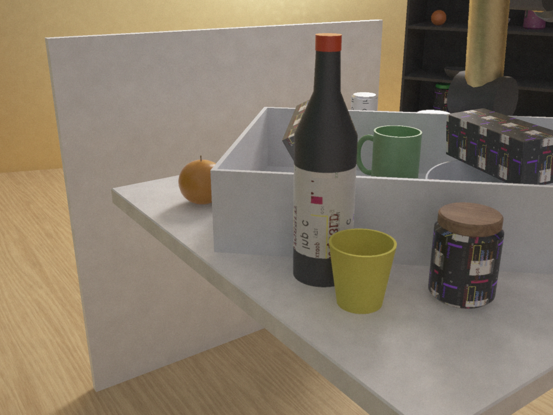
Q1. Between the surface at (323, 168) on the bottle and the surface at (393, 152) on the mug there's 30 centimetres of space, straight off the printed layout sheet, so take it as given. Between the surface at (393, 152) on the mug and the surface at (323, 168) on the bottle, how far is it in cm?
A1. It comes to 30 cm.

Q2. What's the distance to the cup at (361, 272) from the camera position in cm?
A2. That's 58.2 cm.

